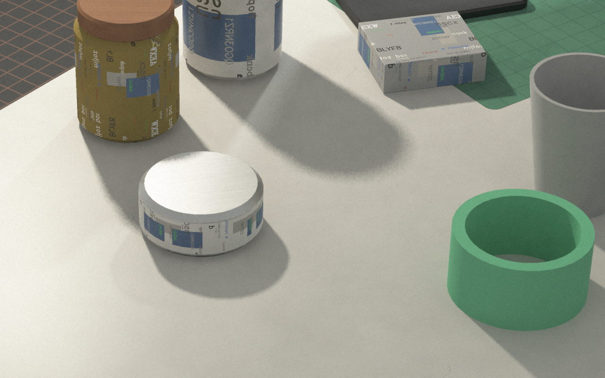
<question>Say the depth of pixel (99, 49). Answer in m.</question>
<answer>It's roughly 1.43 metres from the lens.</answer>
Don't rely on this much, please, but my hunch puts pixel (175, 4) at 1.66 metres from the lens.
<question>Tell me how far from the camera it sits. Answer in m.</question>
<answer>About 3.35 metres.</answer>
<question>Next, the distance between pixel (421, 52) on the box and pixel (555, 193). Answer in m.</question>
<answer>I'd say 0.2 metres.</answer>
